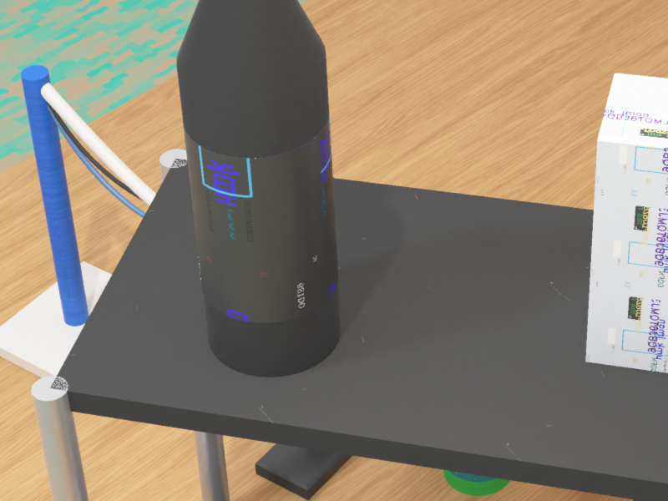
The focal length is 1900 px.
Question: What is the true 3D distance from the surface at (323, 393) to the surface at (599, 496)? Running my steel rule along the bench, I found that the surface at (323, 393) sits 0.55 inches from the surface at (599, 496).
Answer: I think there's been a mix-up: it looks like 17.8 inches, not 0.55 inches.

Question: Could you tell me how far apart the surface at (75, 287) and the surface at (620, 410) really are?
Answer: 25.7 inches

